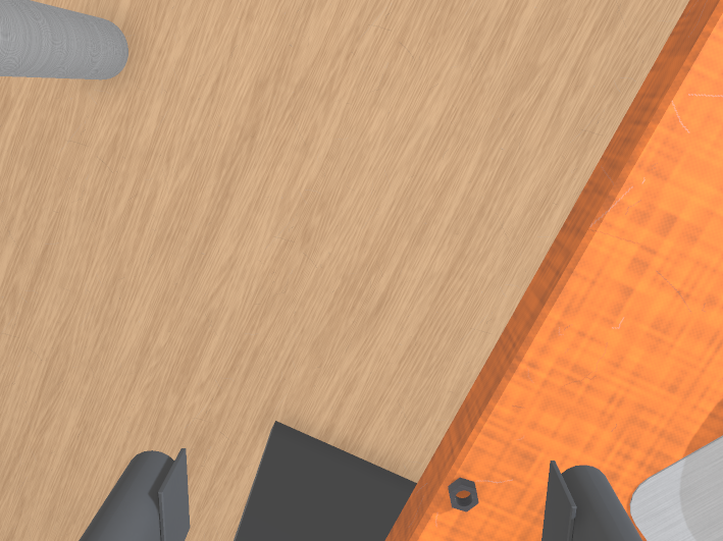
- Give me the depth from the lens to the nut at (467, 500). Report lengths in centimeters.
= 24
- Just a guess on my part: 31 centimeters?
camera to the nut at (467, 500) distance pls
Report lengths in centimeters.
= 24
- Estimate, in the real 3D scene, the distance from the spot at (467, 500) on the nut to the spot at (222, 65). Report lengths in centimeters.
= 93
